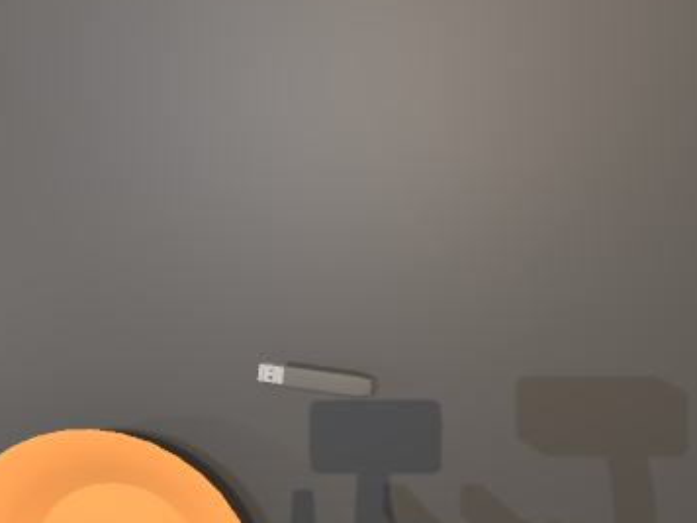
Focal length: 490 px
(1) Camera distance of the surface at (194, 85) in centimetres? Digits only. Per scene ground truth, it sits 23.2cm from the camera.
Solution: 23.2
